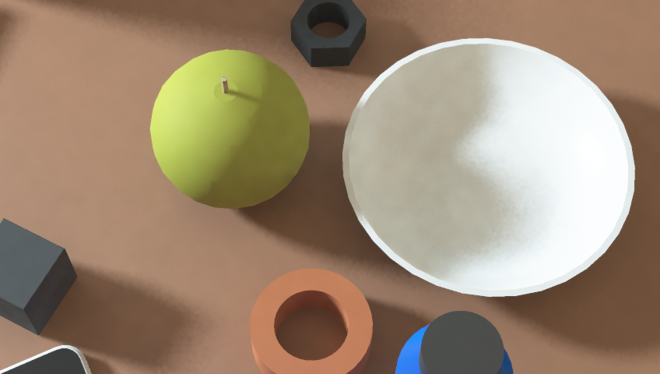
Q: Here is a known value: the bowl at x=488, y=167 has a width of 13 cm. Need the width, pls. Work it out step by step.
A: True size ~ 13.0 cm (your figure)
There's nothing to calculate: the width is 13.0 cm.
